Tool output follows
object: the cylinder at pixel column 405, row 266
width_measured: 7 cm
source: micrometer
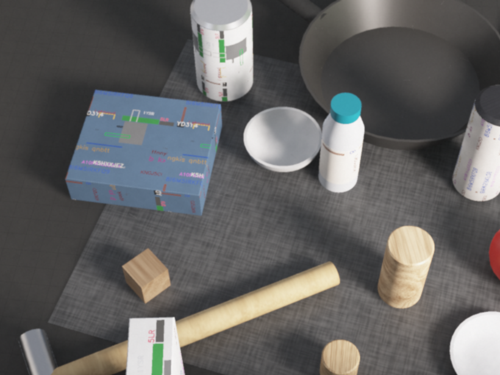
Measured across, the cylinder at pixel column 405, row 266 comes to 7 cm.
